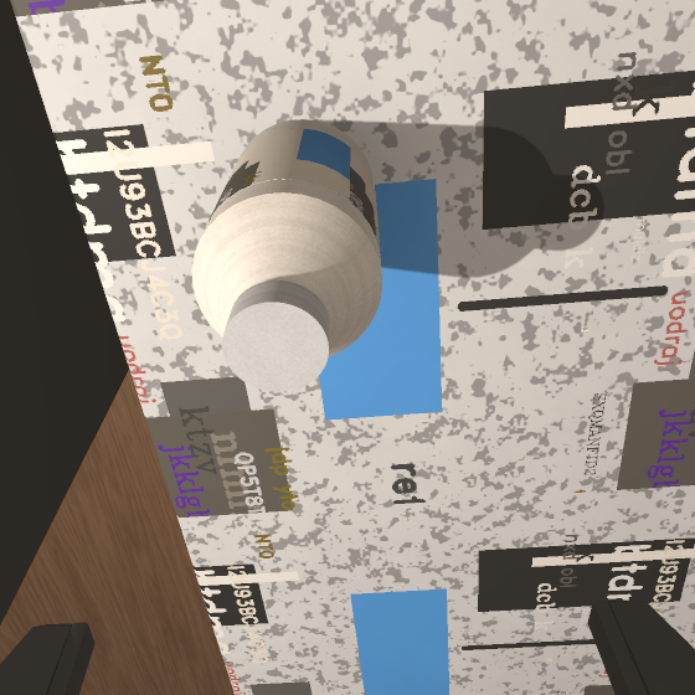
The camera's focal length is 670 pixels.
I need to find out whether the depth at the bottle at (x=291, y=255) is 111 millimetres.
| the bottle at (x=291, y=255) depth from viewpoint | 199 millimetres |
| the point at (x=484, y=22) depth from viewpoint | 263 millimetres |
